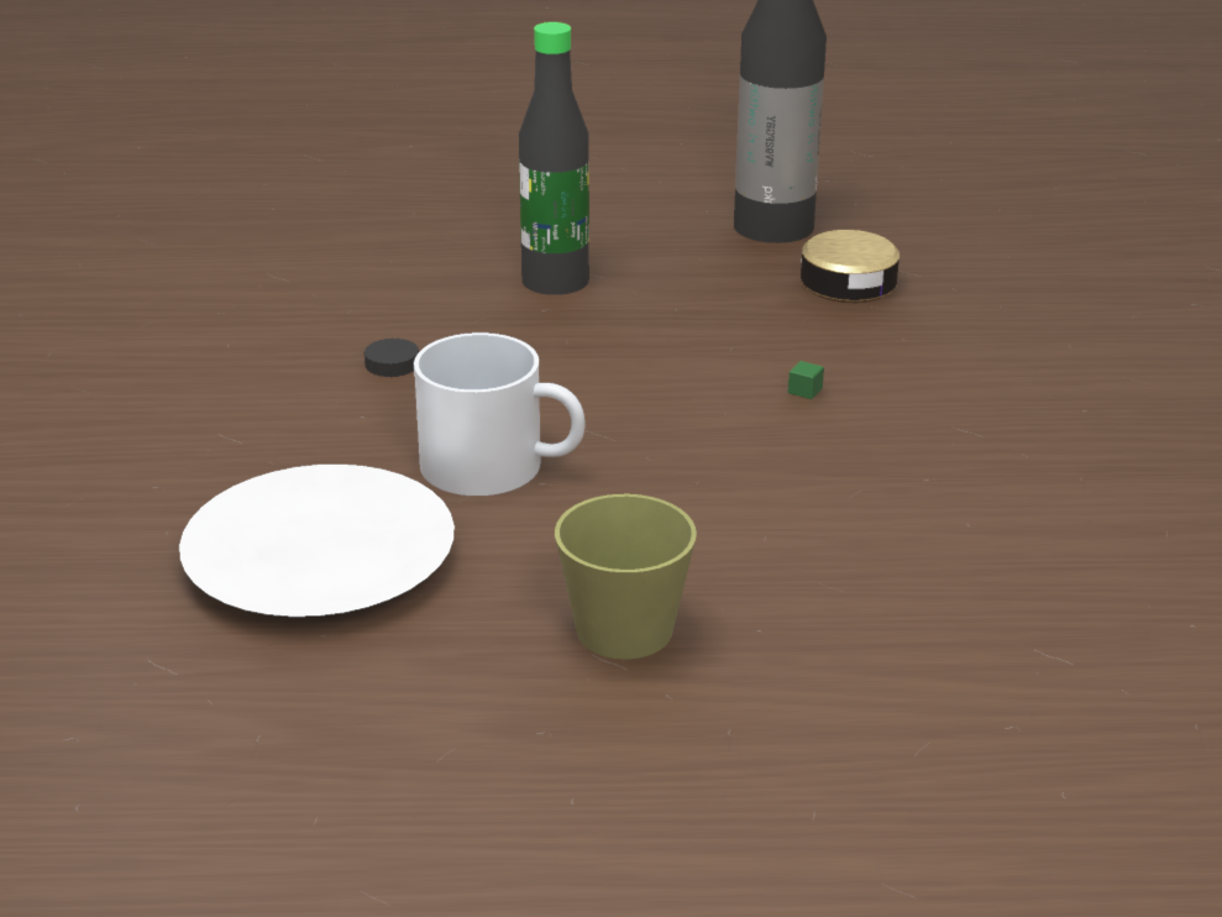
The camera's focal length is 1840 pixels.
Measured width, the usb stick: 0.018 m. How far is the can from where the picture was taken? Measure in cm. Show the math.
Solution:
Actual size ~ 8.3 cm
Edge pixels: (801, 266), (897, 266)
Size in pixels = 897 - 801 = 96 px
Distance = focal length * actual size / size in pixels = 1840 * 8.3 / 96 = 159.1 cm
